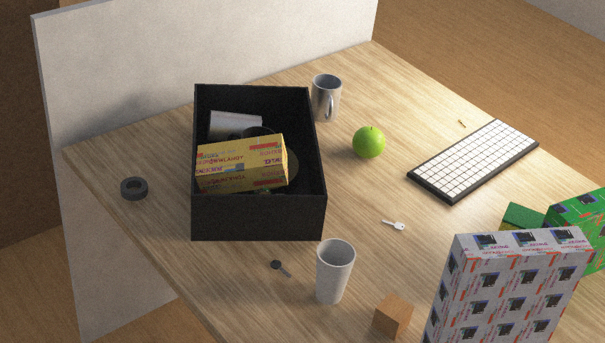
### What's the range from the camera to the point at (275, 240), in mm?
1450 mm.

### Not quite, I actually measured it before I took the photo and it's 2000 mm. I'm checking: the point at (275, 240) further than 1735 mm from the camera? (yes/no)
Yes.

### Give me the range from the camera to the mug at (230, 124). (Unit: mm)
2195 mm.

